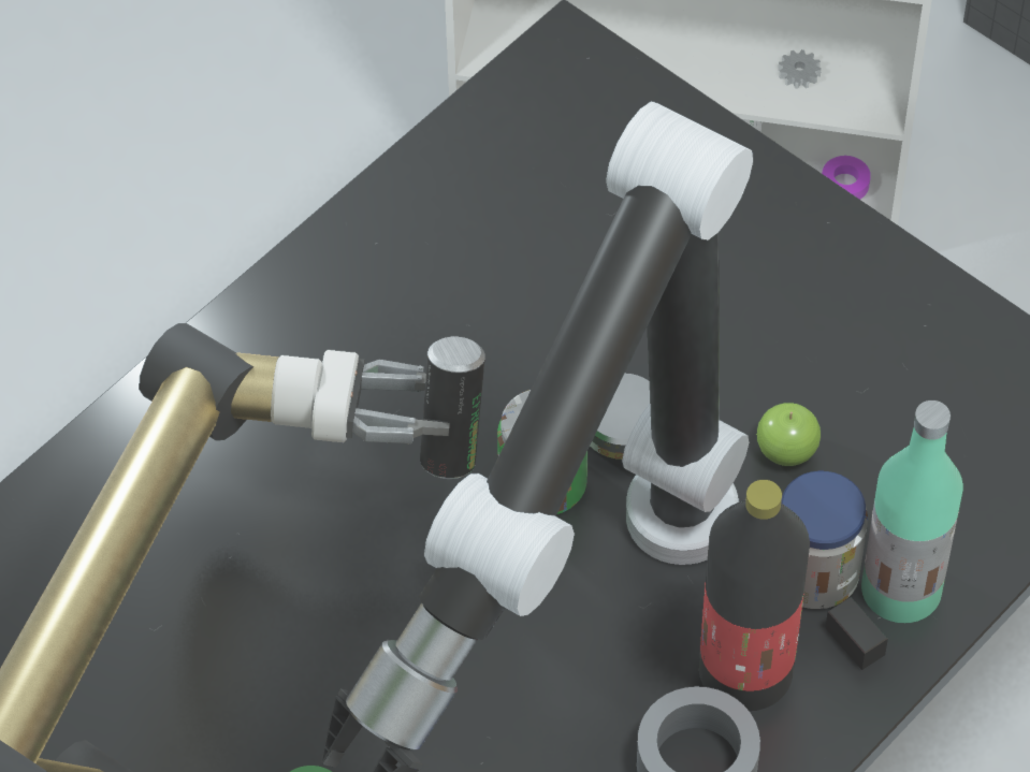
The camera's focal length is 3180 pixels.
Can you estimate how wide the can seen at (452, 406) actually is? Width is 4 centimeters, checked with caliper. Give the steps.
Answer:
Actual span ≈ 4.0 cm, as given
So the width is 4.0 cm.
